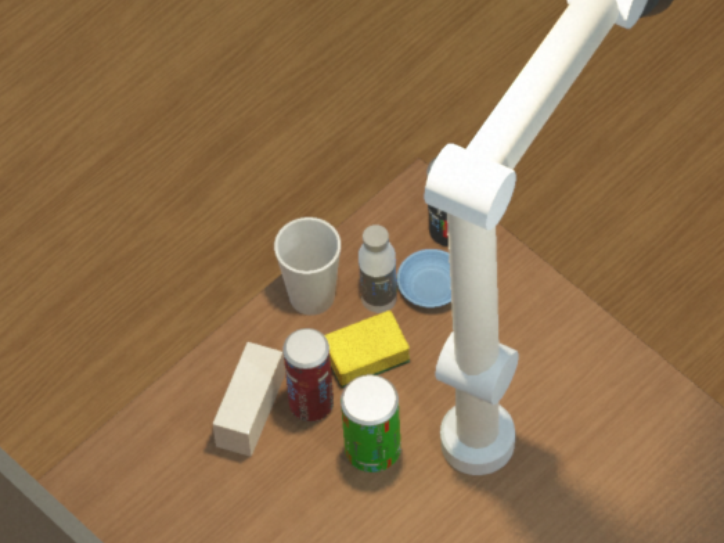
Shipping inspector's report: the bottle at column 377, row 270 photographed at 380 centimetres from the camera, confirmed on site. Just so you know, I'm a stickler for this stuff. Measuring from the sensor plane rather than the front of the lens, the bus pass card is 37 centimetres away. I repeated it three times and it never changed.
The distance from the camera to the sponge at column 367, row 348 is 381 centimetres.
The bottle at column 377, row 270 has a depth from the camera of 380 centimetres.
